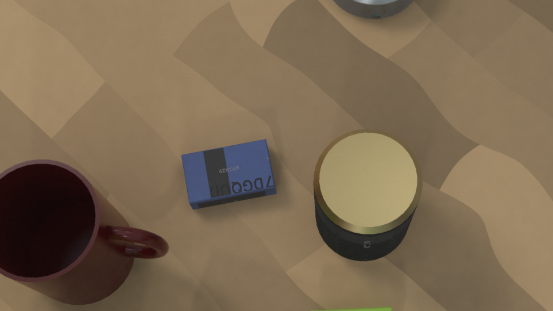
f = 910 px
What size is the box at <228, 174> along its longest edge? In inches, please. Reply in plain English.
2.7 inches, roughly.

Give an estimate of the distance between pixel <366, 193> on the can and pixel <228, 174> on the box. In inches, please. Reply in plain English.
About 5.5 inches, straight-line.

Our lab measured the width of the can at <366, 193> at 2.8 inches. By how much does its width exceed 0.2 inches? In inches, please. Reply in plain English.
That would be 2.6 inches.

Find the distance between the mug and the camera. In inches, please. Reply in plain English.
The camera is 28.1 inches from the mug.

